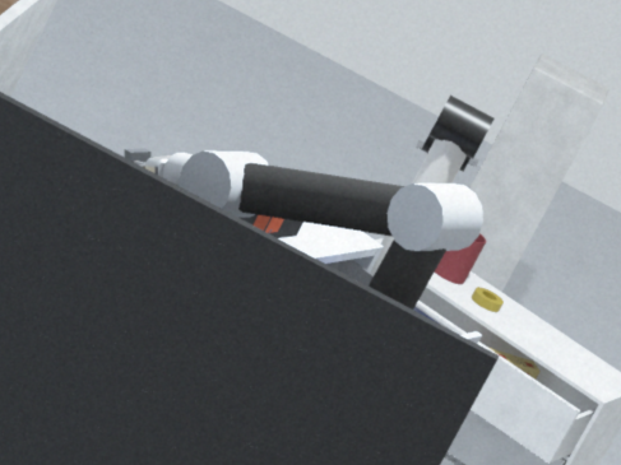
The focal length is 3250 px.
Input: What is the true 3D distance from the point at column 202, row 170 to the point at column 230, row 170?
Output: 0.05 metres.
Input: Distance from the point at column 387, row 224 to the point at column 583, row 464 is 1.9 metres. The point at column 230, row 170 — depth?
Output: 5.17 metres.
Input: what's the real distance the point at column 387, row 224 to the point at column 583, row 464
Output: 1.9 metres.
